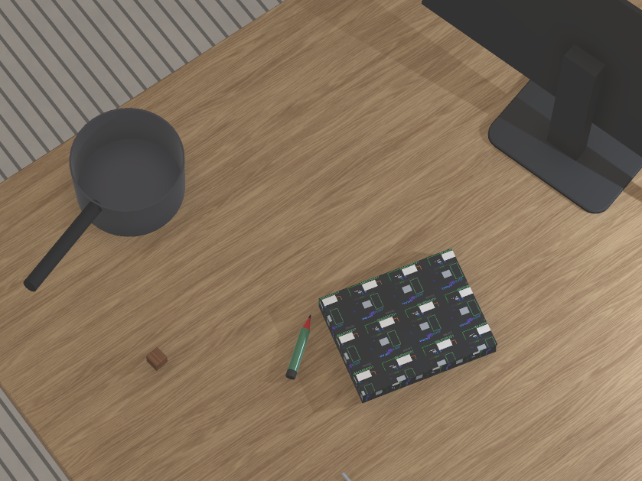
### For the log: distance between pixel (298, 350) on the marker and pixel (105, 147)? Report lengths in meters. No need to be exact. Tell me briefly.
Looks like 0.4 metres.

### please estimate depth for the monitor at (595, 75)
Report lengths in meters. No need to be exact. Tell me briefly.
Close to 3.7 metres.

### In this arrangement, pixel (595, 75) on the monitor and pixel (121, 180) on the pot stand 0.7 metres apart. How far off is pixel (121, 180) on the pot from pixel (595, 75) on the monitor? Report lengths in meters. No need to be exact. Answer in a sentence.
It's 0.7 metres.

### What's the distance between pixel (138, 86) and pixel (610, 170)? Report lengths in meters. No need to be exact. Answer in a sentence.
I get 1.2 metres.

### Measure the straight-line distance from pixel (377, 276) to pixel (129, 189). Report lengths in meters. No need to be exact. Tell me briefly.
0.4 metres

